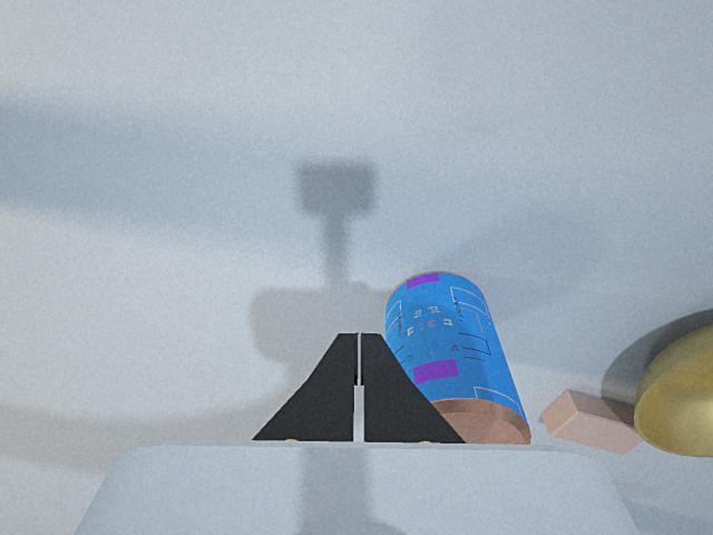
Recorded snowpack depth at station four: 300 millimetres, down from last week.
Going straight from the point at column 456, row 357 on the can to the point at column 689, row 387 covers 254 millimetres.
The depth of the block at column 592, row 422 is 313 millimetres.
